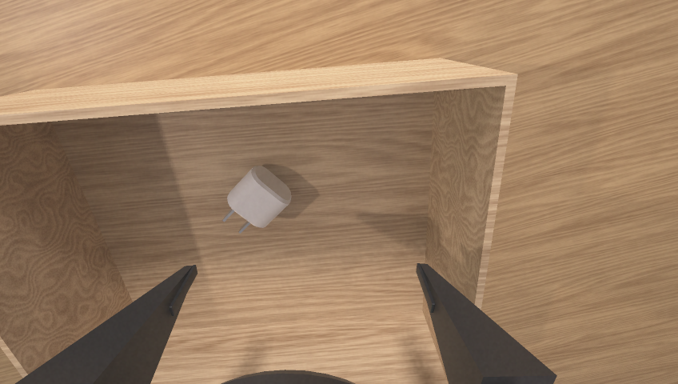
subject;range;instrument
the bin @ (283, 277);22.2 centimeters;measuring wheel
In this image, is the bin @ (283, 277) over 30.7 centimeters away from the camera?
no
